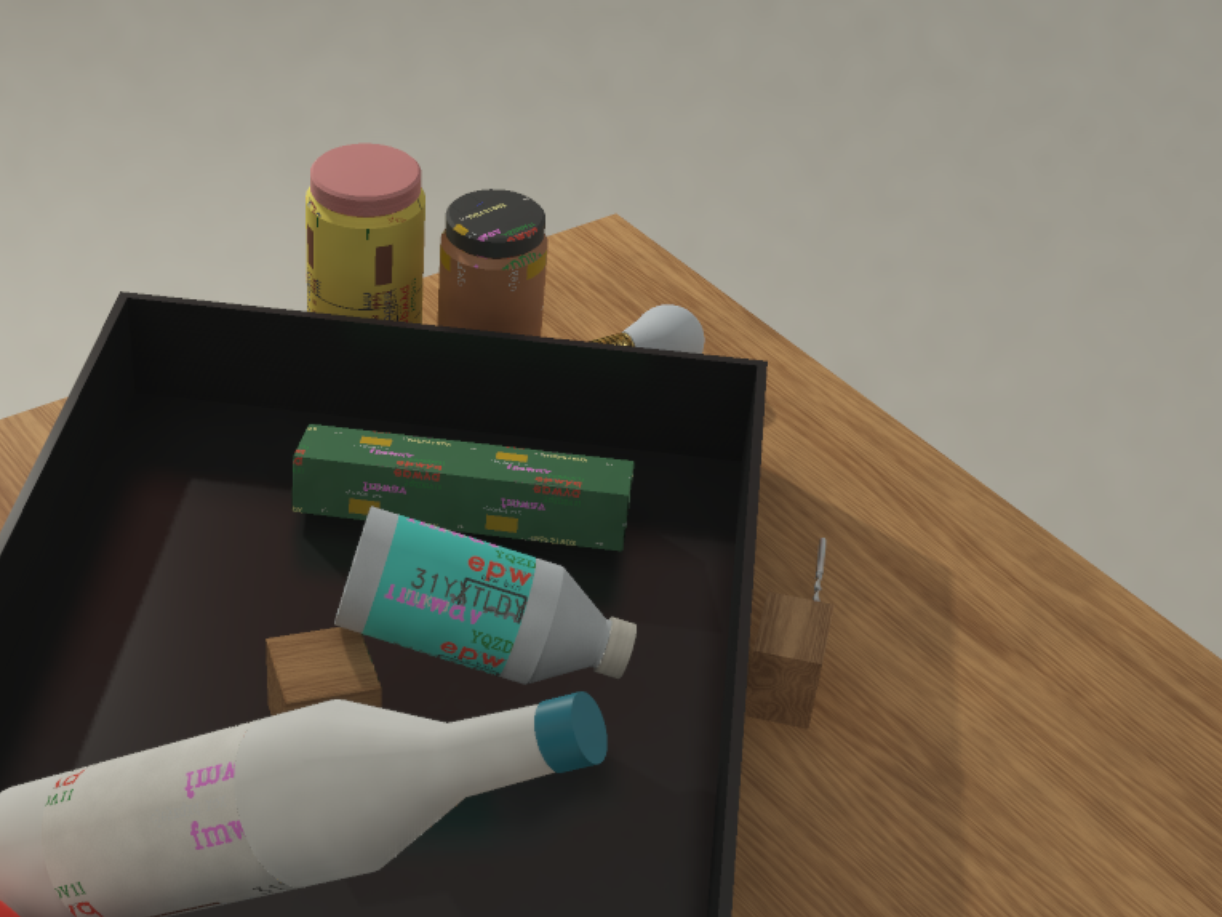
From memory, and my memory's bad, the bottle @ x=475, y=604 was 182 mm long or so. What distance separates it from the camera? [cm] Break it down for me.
True span ≈ 15.1 cm
Endpoints: (353, 565), (631, 653)
Span in pixels = √((631 - 353)² + (653 - 565)²) = 292 px
Focal length ≈ 2040 px
Distance = focal length · true span / span in pixels = 2040 · 15.1 / 292 = 105.5 cm
